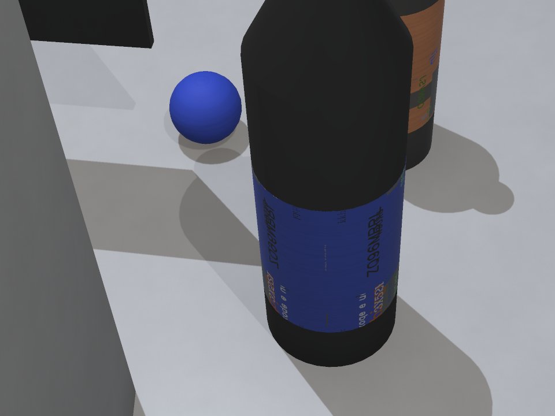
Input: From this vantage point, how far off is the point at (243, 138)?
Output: 31.4 inches
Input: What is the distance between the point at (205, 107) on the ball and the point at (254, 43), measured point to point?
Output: 10.4 inches
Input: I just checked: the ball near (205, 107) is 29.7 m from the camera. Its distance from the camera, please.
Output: That 29.7 m doesn't fit this picture. I'd estimate 29.7 inches.
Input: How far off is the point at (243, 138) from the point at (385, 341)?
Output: 8.7 inches
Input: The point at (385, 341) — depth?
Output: 26.1 inches
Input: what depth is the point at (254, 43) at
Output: 19.4 inches
